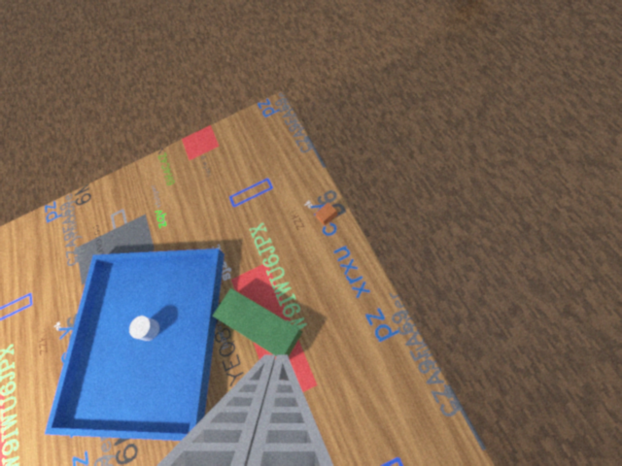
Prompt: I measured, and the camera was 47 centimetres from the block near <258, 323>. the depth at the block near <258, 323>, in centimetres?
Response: 47 centimeters.

